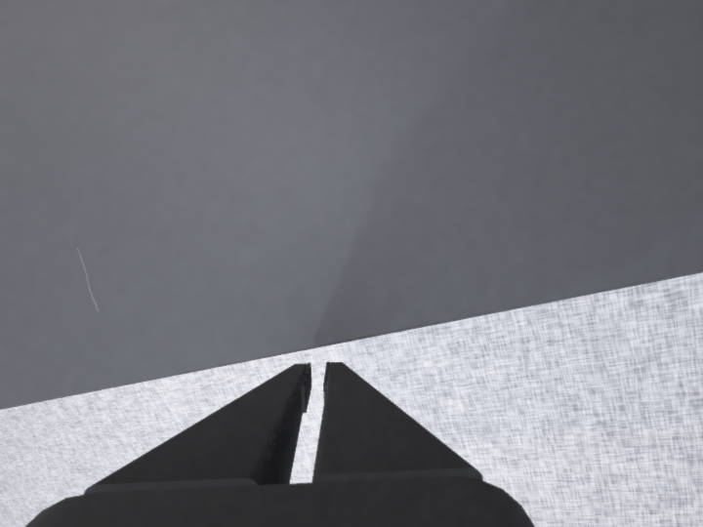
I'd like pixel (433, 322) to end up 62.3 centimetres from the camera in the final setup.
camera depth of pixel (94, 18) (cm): 11.6
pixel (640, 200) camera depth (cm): 9
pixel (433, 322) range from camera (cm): 11.4
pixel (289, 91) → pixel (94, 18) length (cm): 8.3
